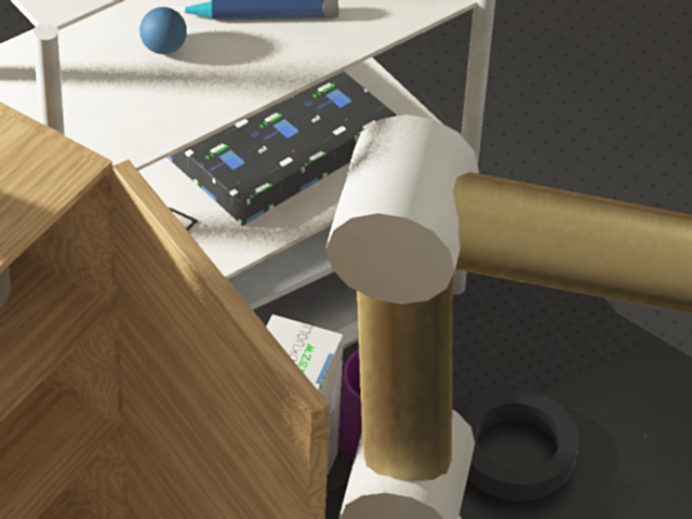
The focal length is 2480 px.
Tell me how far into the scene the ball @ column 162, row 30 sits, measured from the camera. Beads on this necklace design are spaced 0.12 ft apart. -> ~6.7 ft
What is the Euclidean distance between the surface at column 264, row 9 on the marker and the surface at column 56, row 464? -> ~1.5 ft
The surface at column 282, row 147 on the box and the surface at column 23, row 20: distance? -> ~5.7 ft
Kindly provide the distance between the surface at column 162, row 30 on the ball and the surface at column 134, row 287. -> ~1.1 ft
